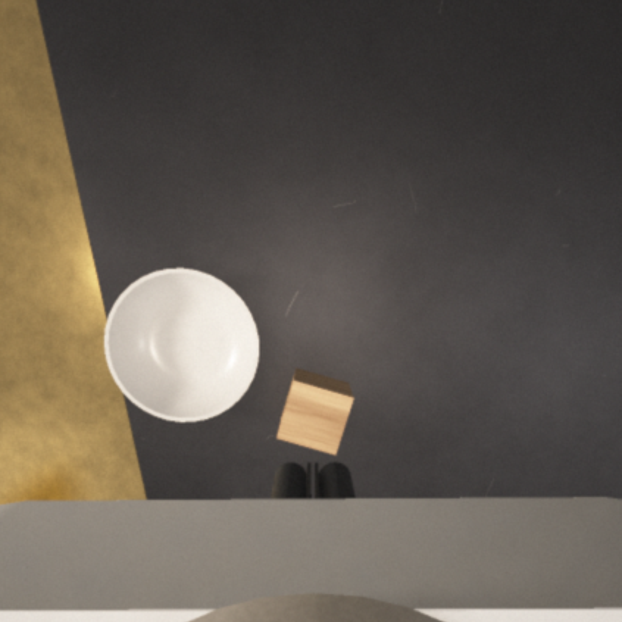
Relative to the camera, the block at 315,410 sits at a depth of 306 mm.
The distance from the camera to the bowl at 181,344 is 344 mm.
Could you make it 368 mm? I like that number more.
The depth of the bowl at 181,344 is 344 mm.
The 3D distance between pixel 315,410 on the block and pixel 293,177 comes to 176 mm.
